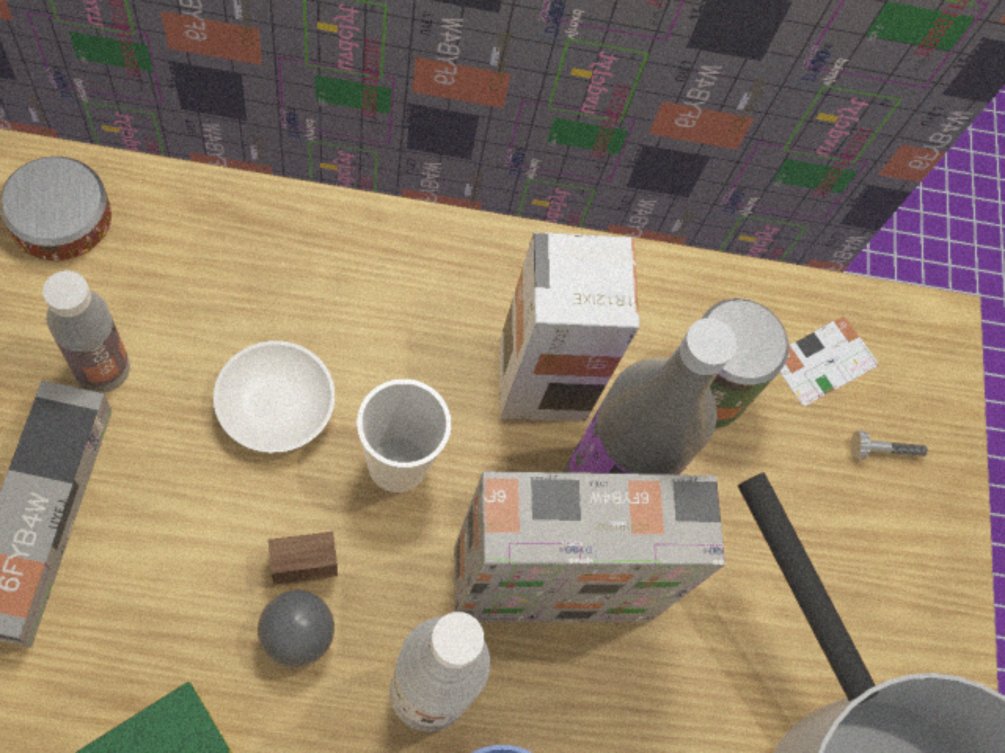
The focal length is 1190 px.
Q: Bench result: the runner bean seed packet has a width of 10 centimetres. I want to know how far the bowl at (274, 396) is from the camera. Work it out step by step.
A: Actual size ≈ 9.4 cm
Opposite edges: (214, 396), (333, 396)
Size in pixels = 333 − 214 = 119 px
Distance from the camera = focal length × actual size ÷ size in pixels = 1190 × 9.4 ÷ 119 = 94.0 cm
